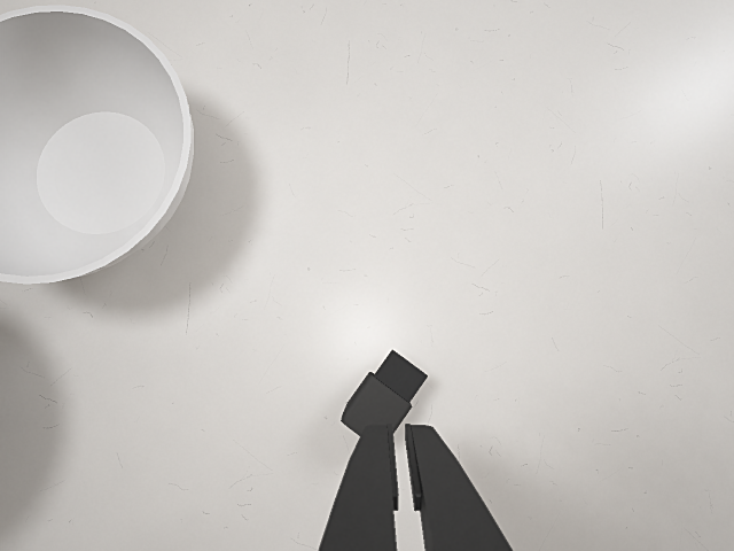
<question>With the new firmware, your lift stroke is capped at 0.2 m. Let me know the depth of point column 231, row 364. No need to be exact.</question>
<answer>0.19 m</answer>
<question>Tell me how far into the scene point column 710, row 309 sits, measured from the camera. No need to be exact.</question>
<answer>0.2 m</answer>
